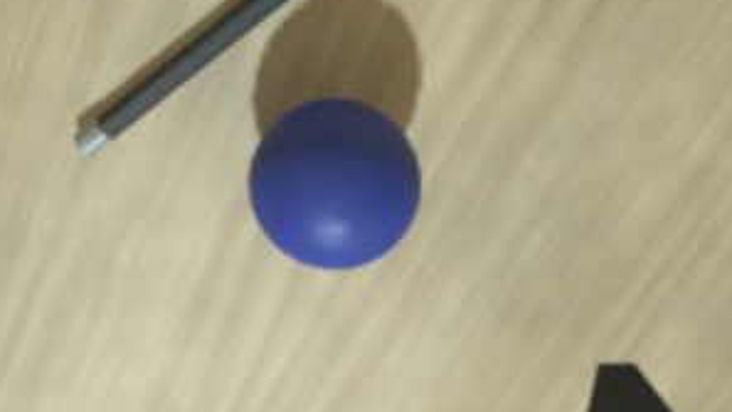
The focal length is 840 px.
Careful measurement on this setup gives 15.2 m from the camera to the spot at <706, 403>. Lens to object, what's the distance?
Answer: I think there's been a mix-up: it looks like 15.2 inches, not 15.2 m.
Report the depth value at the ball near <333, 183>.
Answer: 9.9 inches
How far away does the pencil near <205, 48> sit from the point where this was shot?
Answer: 10.6 inches
